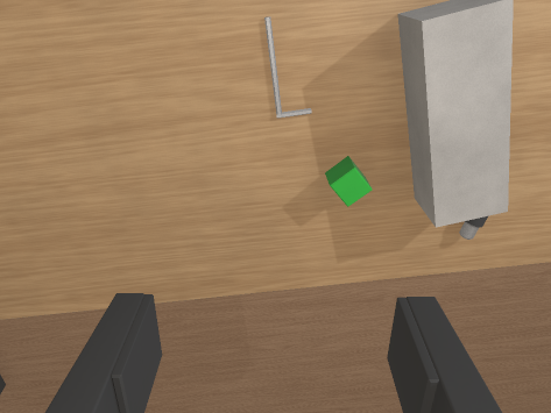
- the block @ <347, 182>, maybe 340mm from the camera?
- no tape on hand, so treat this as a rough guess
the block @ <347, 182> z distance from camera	320mm
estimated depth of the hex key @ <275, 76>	303mm
